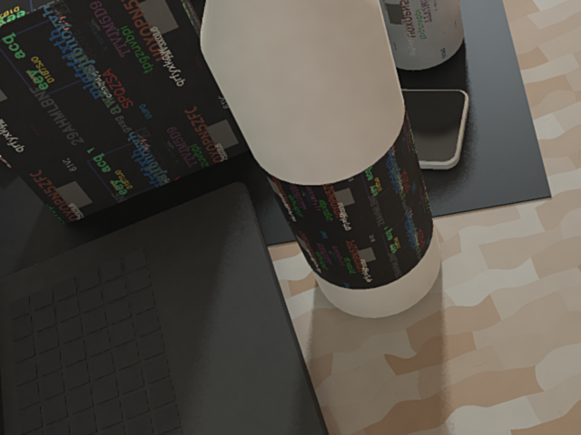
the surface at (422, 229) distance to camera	20.2 in
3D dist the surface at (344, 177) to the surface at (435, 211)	7 in
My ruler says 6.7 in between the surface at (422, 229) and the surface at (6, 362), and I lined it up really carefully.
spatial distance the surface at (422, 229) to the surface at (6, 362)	6.7 in
